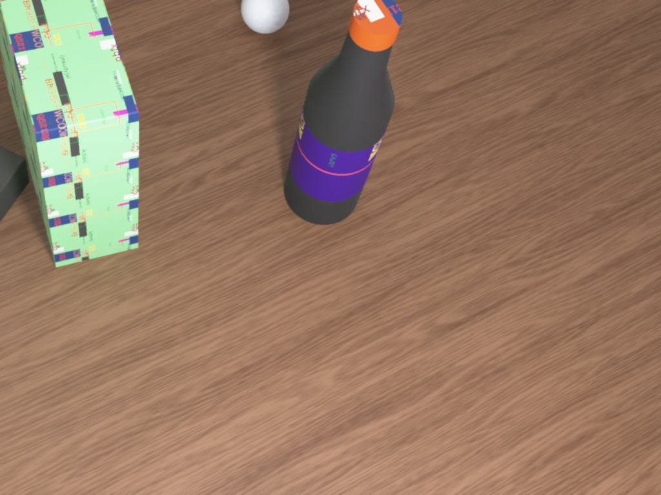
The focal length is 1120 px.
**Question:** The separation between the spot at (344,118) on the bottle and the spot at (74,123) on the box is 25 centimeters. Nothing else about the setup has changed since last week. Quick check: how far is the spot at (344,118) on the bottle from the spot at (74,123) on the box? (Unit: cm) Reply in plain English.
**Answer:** As the crow flies, the spot at (344,118) on the bottle to the spot at (74,123) on the box is 25 centimetres.

